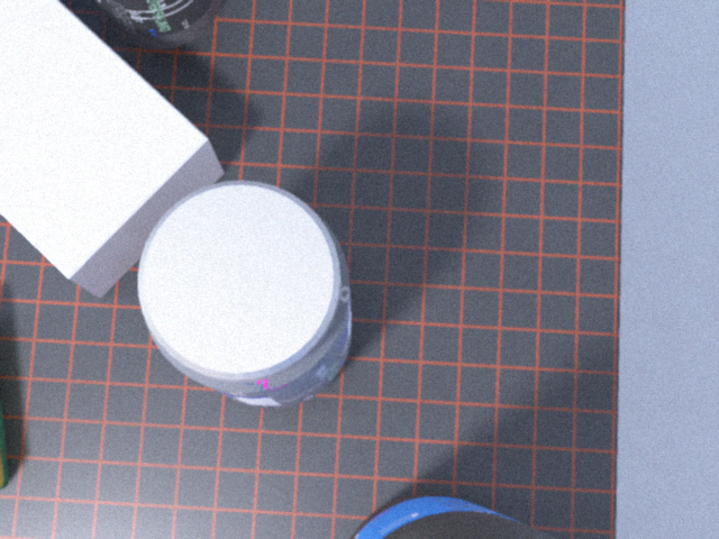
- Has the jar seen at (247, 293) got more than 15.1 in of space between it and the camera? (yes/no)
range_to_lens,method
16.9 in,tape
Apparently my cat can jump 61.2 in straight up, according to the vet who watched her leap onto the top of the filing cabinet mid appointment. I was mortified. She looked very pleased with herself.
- Yes
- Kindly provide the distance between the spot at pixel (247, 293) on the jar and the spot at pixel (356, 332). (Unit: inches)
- ~7.4 in
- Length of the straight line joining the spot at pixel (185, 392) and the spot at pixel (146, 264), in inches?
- ~7.4 in
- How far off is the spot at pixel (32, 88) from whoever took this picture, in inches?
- ~22.1 in
